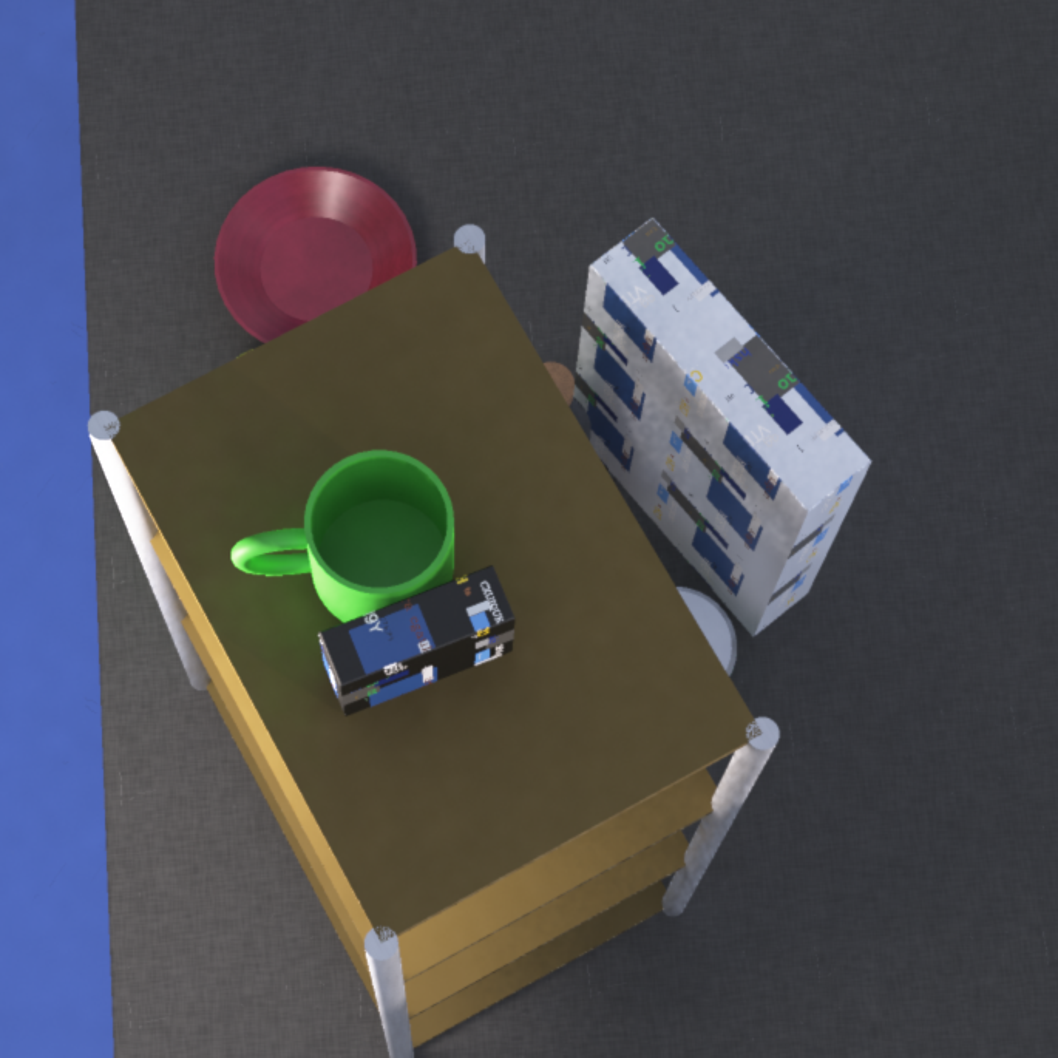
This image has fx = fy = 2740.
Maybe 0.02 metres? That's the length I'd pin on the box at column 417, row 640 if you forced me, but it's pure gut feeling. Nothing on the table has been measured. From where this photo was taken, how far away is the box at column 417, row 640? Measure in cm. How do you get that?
Actual size ≈ 9.0 cm
Opposite edges: (329, 675), (508, 605)
Size in pixels = √((508 - 329)² + (675 - 605)²) = 192 px
Depth = focal length × actual size / size in pixels = 2740 × 9.0 / 192 = 128.4 cm
